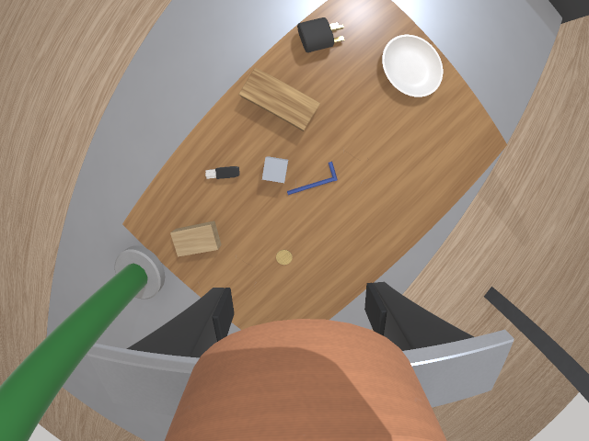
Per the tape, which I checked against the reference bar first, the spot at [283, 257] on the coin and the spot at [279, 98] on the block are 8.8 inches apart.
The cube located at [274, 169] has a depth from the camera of 14.1 inches.
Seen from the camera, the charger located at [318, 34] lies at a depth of 12 inches.
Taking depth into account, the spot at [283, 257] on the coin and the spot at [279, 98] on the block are 8.8 inches apart.
